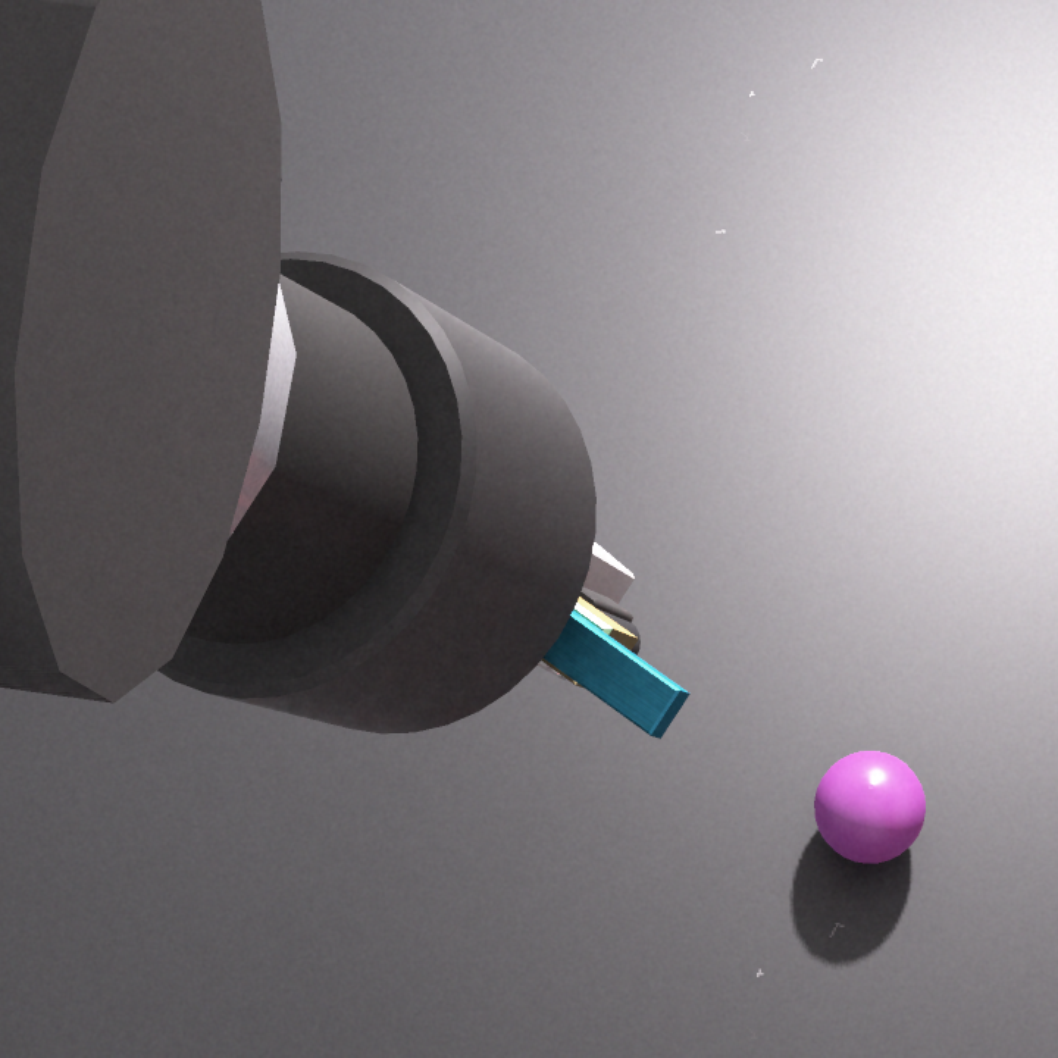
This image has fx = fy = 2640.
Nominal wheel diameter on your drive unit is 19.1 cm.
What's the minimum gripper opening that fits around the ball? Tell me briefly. My estimate is 2.8 cm.
